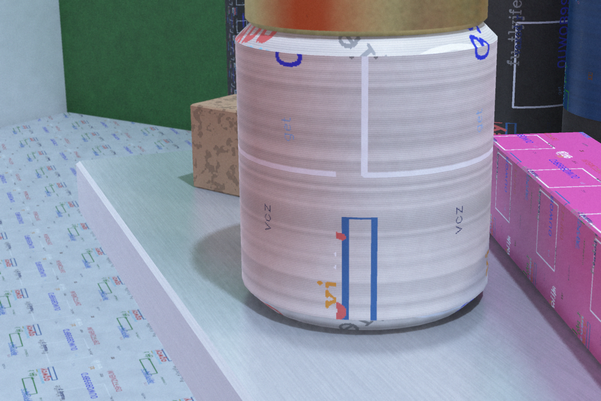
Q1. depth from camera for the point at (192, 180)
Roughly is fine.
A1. 21 inches

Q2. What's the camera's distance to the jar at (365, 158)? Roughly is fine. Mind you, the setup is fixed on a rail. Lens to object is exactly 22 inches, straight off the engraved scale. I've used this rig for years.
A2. 22 inches

